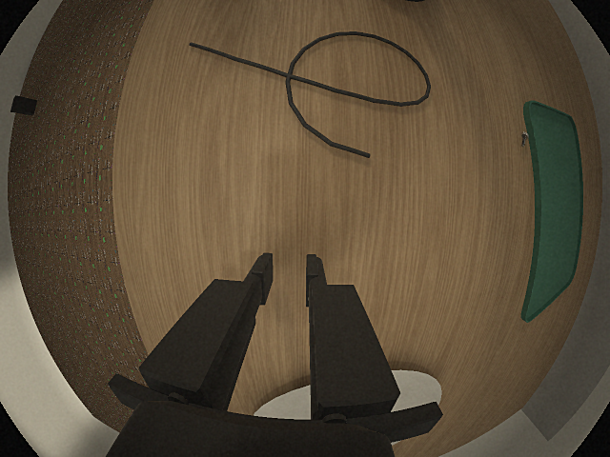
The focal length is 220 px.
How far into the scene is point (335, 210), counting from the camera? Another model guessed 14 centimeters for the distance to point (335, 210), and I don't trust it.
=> 16 centimeters.
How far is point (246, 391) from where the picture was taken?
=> 19.2 centimeters.
